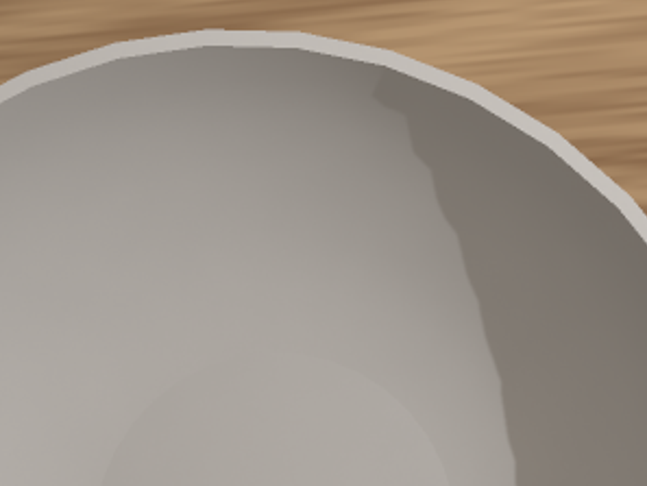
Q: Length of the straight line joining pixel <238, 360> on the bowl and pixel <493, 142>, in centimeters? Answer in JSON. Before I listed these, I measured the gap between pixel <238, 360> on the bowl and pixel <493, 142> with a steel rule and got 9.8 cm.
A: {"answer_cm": 9.8}
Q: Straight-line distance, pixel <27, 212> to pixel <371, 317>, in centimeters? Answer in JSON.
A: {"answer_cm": 9.1}
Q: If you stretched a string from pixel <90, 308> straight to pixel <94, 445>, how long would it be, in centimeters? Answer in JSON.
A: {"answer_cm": 3.7}
